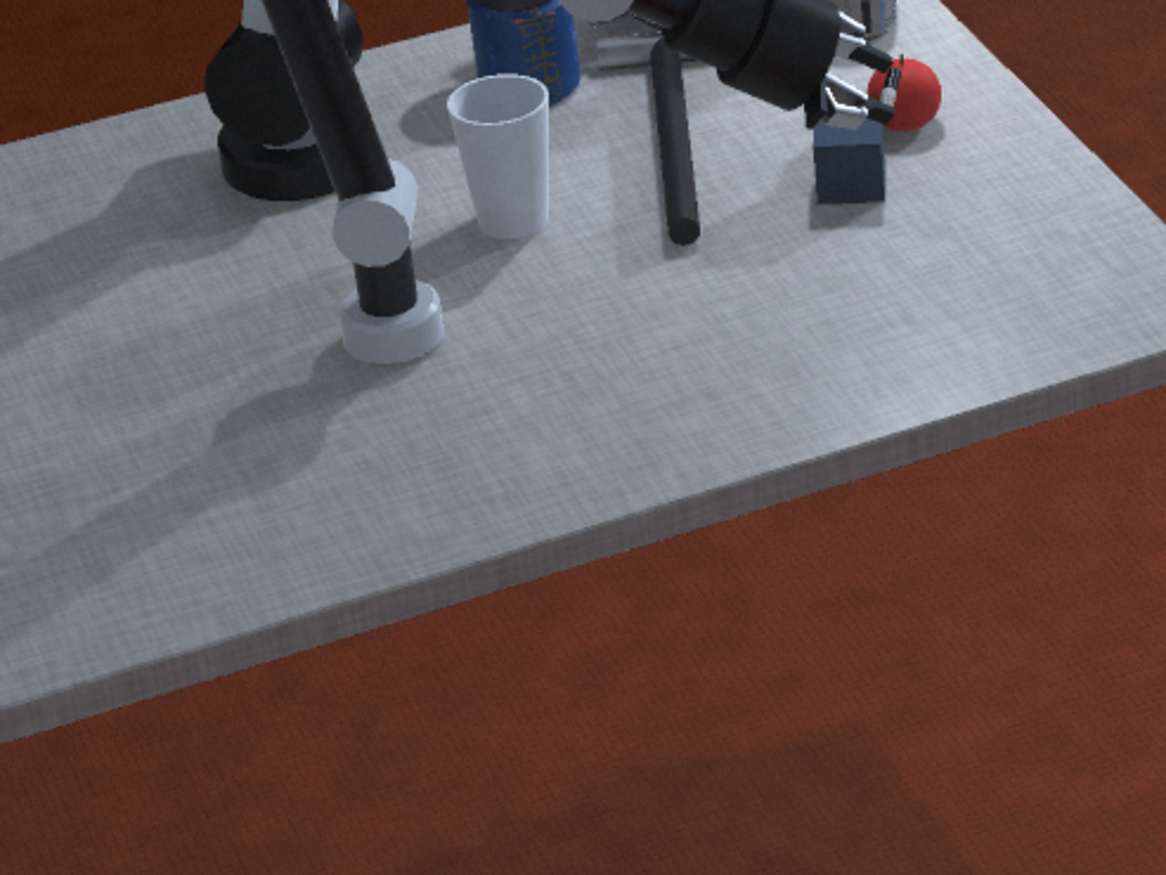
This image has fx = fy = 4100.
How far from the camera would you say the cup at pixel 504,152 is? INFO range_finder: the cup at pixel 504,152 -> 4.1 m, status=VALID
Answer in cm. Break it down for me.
Depth = 410.0 cm, as given
There's nothing to calculate: the depth is 410.0 cm.
